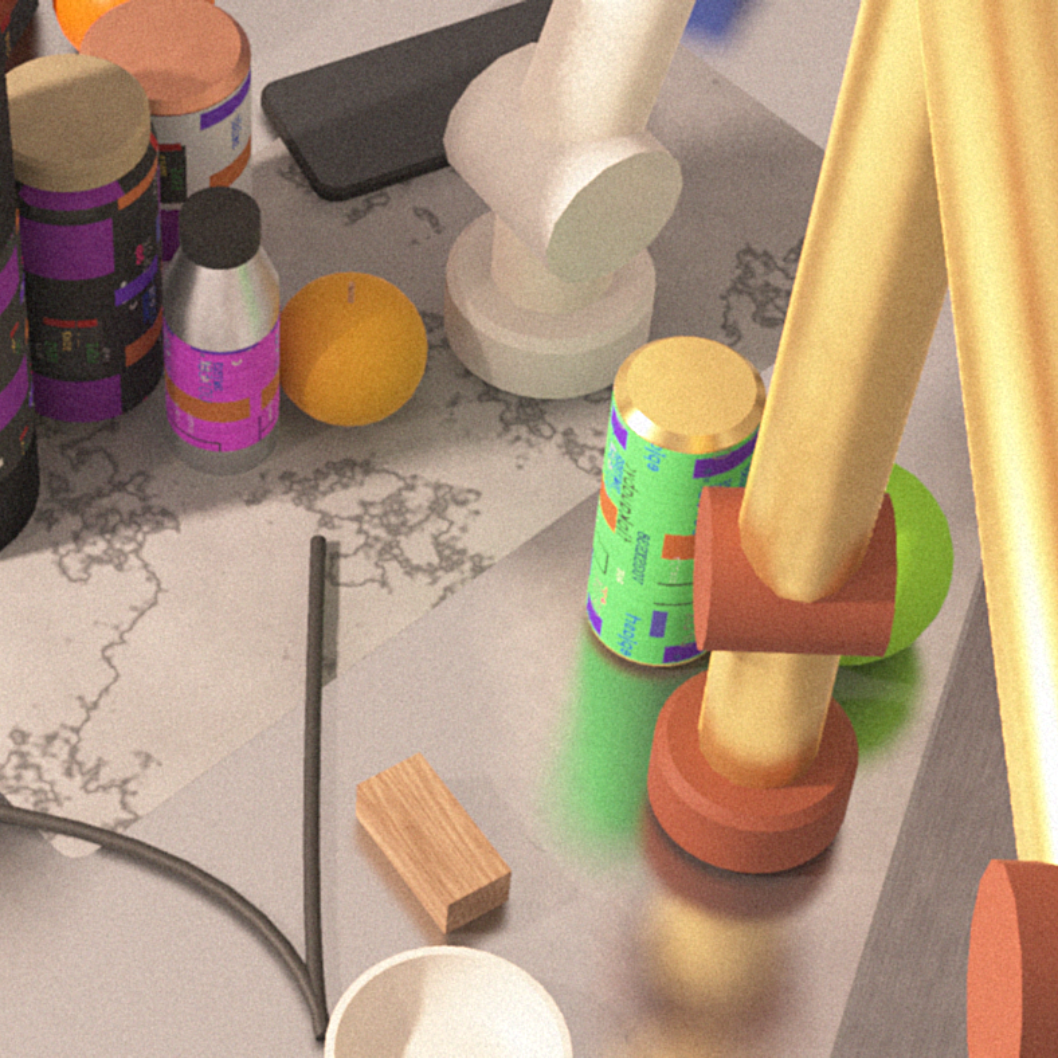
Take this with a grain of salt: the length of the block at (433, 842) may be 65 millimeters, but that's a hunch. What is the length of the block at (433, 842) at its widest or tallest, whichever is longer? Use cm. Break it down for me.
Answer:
Depth ≈ 117.4 cm
Edges: (380, 772), (485, 912)
Size in pixels = √((485 − 380)² + (912 − 772)²) = 175 px
Focal length ≈ 3310 px
True size = depth × size in pixels ÷ focal length = 117.4 × 175 ÷ 3310 = 6.2 cm
